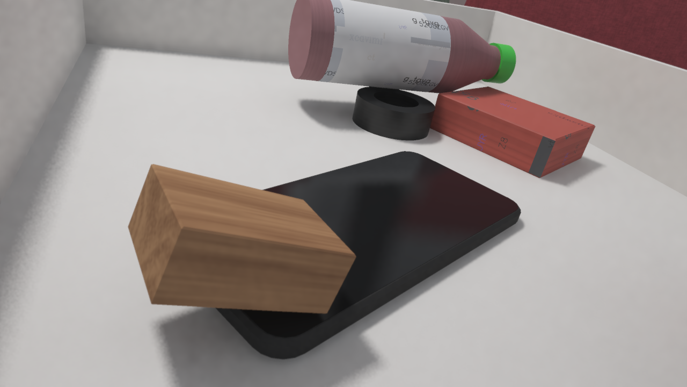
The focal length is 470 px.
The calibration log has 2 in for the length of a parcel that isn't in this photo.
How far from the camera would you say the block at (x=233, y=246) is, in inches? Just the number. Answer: 4
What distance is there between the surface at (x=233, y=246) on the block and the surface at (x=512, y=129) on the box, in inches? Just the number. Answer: 9
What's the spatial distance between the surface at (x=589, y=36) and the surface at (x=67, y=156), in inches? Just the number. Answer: 128
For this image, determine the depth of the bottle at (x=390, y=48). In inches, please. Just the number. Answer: 12
